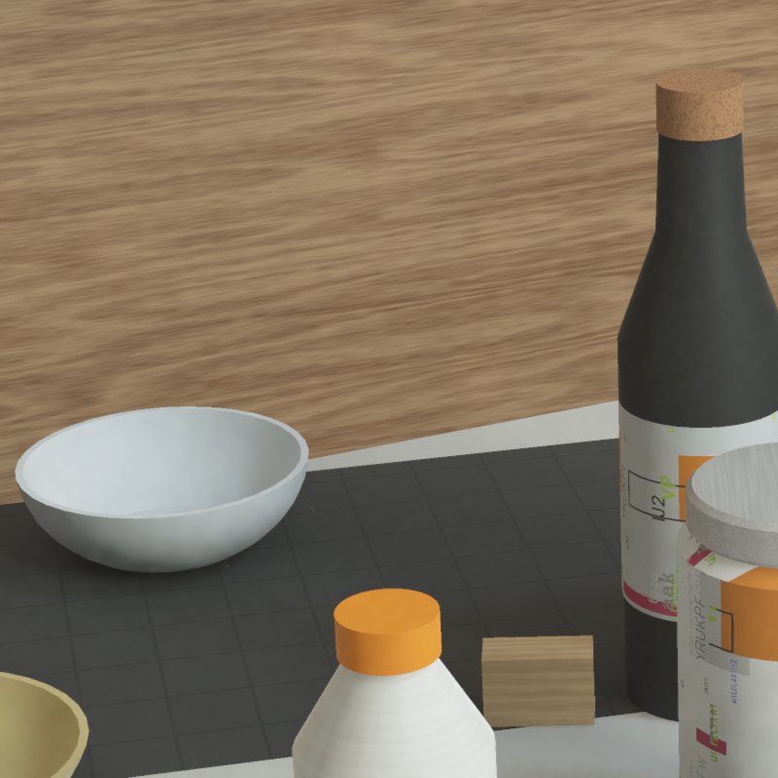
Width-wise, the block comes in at 40 millimetres.
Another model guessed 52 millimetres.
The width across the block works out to 40 millimetres.
